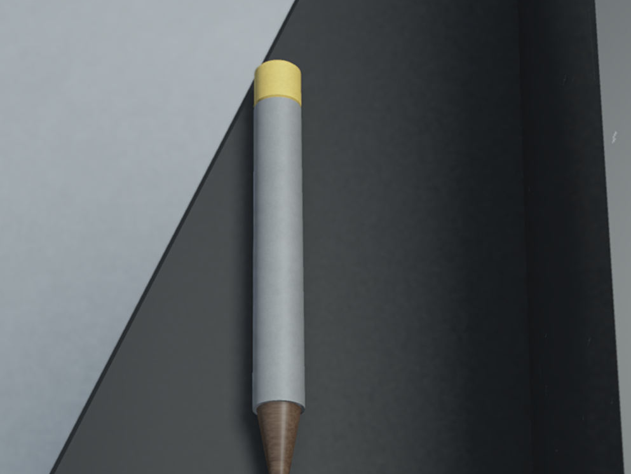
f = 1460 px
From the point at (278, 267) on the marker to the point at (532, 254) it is 7.6 cm.
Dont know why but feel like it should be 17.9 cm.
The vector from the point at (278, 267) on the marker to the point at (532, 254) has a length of 7.6 cm.
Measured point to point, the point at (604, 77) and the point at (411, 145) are 13.6 cm apart.
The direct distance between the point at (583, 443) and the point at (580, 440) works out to 0.3 cm.
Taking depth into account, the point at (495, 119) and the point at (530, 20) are 3.4 cm apart.
